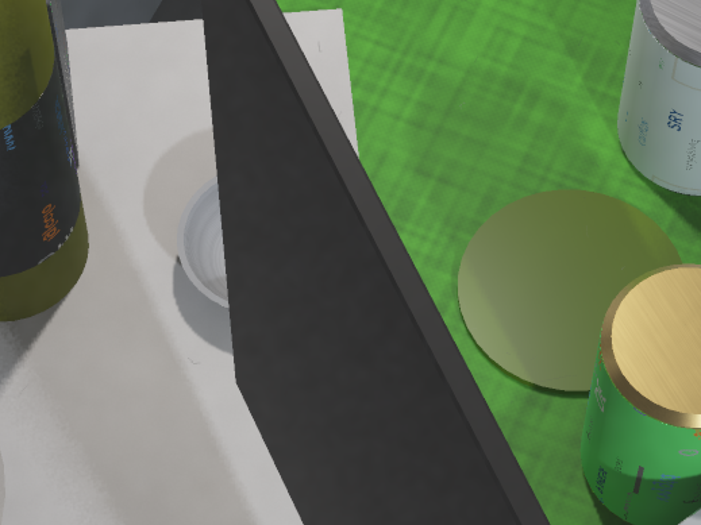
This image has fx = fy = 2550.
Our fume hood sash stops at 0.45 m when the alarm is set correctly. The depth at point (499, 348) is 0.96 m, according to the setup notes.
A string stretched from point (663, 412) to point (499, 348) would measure 0.12 m.
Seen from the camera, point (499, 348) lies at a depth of 0.96 m.
